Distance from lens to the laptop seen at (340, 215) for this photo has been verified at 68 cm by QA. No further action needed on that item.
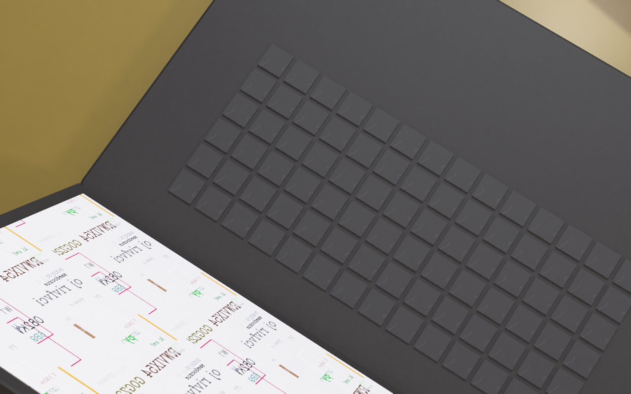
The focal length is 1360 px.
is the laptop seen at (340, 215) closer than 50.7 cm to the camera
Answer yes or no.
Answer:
no
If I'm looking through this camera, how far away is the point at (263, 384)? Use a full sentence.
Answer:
The range from the camera to the point at (263, 384) is 59.4 cm.
